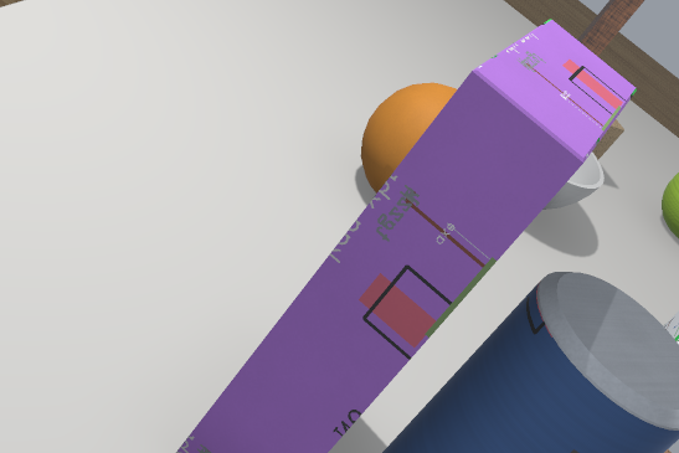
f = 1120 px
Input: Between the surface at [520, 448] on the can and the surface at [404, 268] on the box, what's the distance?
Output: Roughly 7.4 cm
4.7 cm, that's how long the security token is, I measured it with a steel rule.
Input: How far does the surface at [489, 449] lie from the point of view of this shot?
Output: Roughly 35.7 cm
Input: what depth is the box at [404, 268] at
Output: Roughly 32.4 cm
